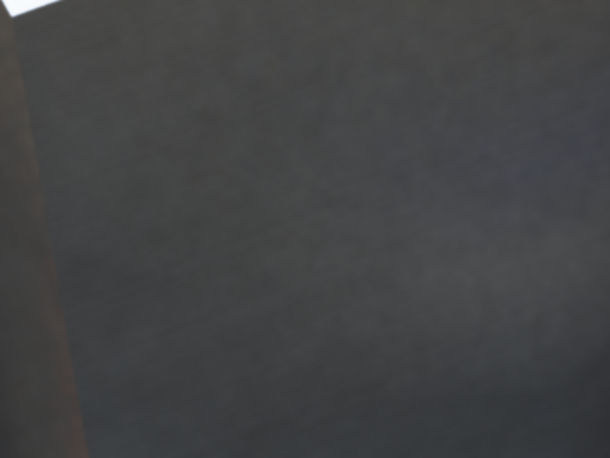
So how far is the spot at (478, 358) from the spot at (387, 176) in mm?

57

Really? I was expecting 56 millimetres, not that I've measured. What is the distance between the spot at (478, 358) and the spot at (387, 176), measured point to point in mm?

57

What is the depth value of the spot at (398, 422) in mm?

541

